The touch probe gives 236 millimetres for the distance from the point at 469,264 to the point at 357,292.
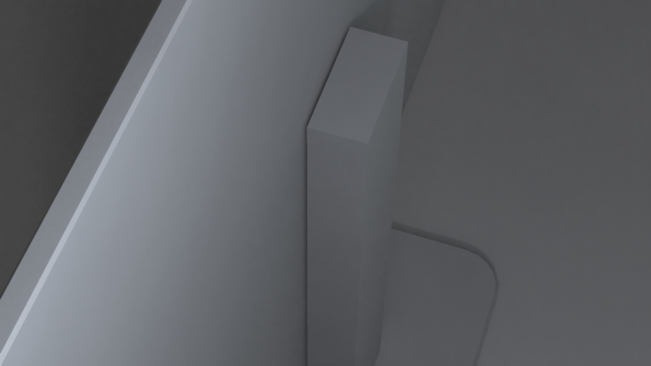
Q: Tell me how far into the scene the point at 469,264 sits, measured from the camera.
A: about 962 millimetres
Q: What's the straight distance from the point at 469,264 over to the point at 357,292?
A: 236 millimetres
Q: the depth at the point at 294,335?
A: about 767 millimetres
